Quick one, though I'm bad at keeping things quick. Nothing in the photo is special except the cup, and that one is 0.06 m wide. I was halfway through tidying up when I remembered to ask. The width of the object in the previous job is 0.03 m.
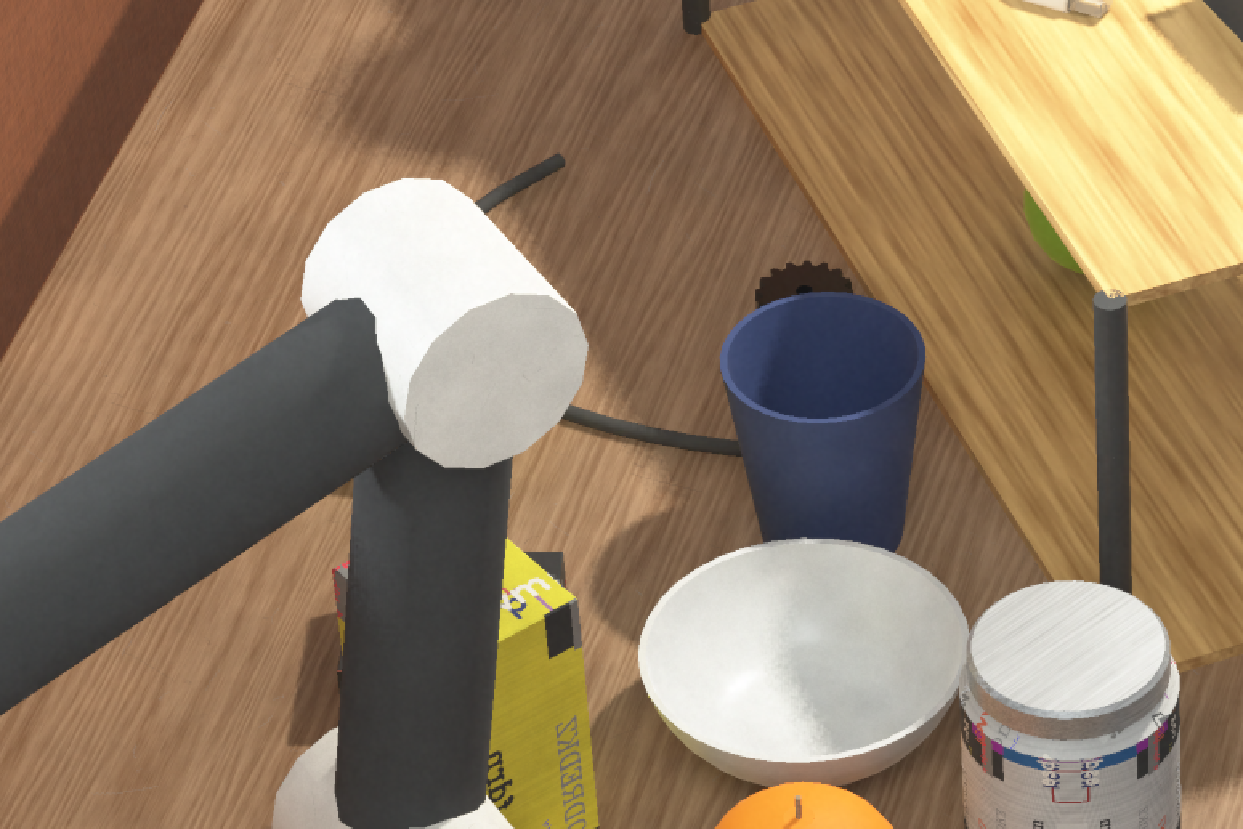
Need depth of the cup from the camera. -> ~2.04 m
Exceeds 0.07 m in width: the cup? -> no
